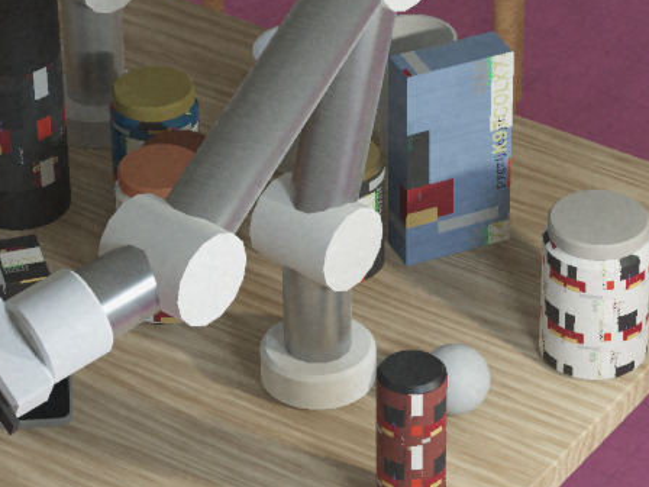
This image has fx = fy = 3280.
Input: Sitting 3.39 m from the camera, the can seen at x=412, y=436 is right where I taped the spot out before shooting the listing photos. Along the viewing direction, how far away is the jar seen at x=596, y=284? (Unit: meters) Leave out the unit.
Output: 3.58
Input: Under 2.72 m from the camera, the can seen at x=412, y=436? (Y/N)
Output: N
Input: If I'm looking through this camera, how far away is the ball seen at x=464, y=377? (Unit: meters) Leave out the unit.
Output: 3.57
